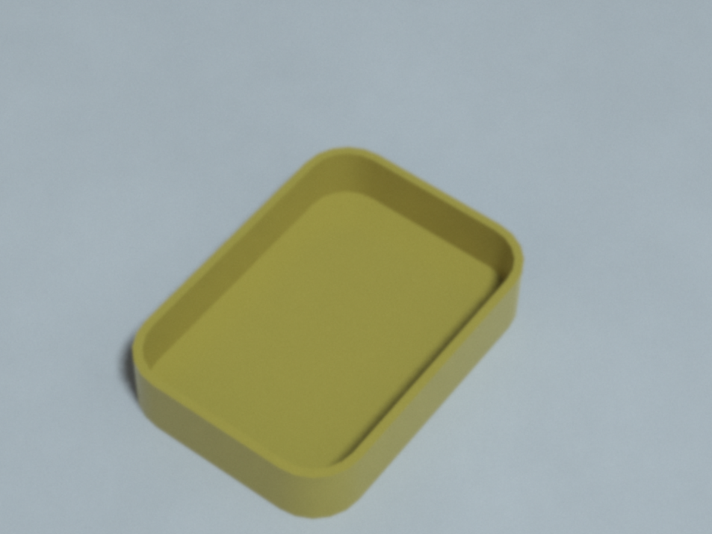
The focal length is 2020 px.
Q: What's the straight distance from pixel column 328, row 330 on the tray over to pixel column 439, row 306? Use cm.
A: 2.9 centimetres
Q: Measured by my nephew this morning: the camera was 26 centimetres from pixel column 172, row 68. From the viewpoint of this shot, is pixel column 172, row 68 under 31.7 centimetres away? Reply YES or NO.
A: YES
